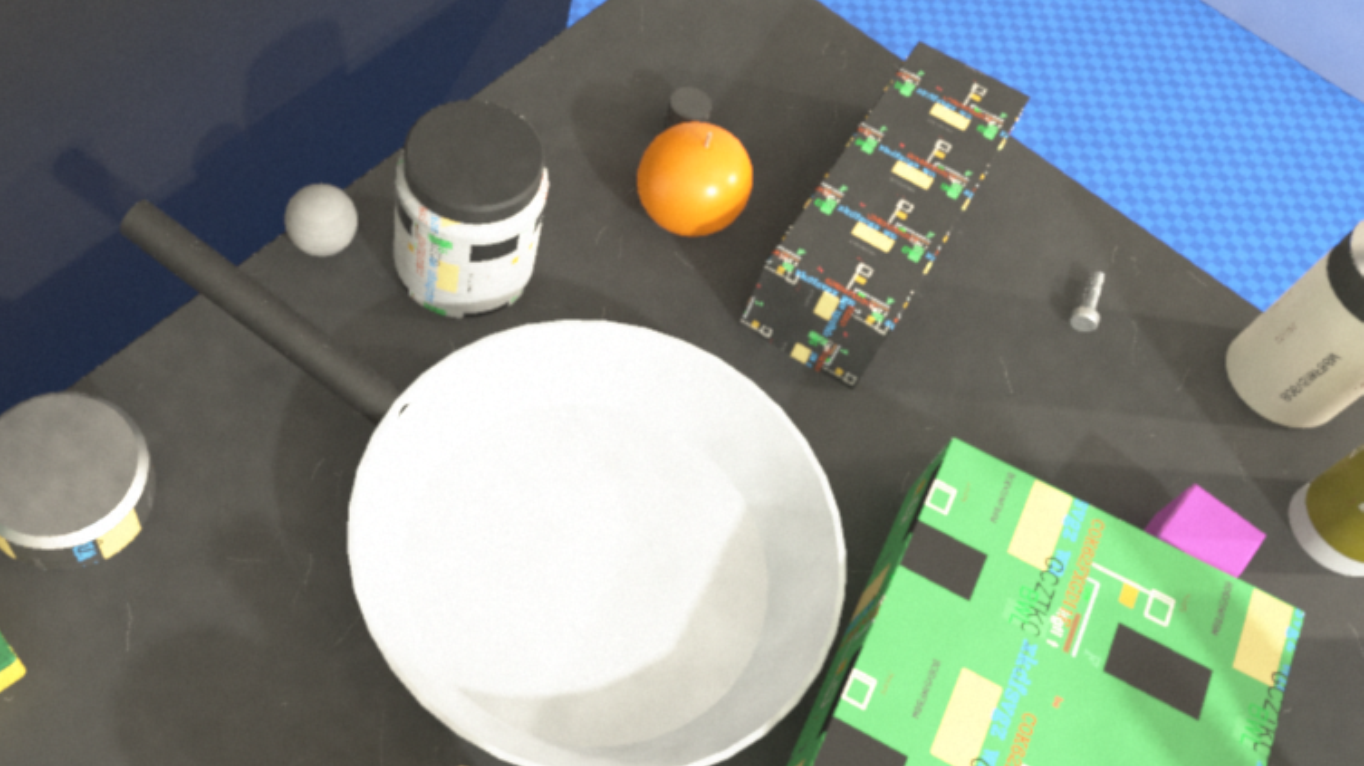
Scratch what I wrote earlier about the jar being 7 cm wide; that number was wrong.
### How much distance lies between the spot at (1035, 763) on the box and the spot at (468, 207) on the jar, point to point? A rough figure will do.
36 cm.

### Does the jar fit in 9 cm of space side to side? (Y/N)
Y.

